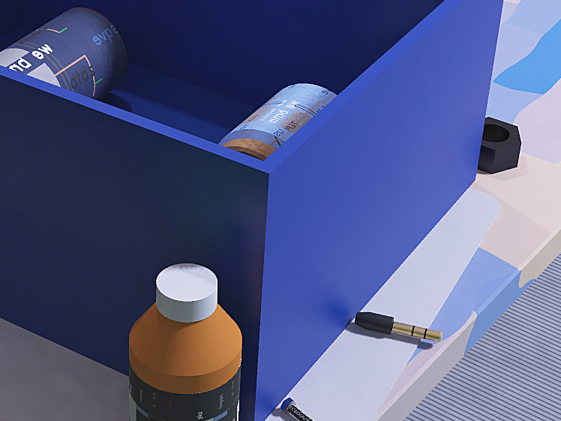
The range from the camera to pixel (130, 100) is 1062 millimeters.
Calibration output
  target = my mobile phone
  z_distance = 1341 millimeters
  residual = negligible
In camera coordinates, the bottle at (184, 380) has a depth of 703 millimeters.
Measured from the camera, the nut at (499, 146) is 1006 millimeters away.
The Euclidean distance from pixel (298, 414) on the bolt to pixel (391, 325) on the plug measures 94 millimeters.
